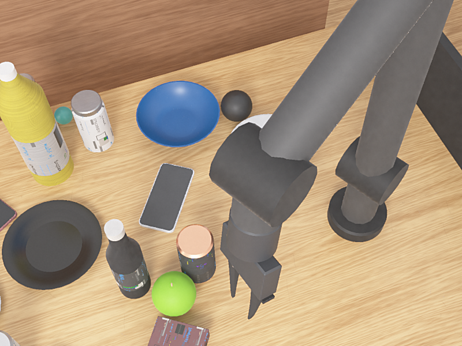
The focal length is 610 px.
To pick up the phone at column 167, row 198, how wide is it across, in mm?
Approx. 74 millimeters.
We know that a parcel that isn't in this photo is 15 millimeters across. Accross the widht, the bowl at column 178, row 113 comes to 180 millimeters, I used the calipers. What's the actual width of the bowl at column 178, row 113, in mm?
180 millimeters.
